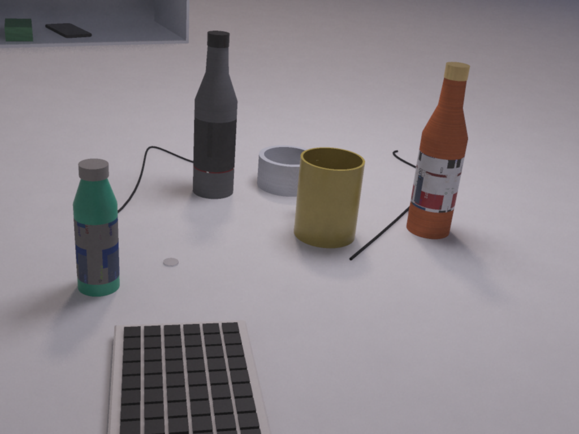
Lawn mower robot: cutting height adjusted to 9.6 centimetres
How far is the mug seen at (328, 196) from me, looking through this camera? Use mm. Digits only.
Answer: 861
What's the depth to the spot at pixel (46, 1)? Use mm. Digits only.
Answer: 1979
